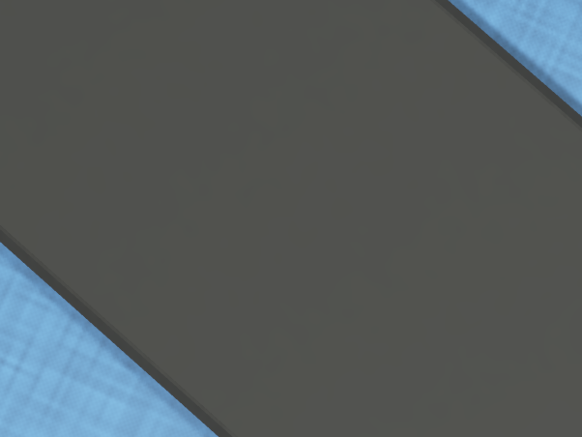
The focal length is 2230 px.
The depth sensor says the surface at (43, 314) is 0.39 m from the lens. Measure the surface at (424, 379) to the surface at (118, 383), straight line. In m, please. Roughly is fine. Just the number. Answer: 0.05
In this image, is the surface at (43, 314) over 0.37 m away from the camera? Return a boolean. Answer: true
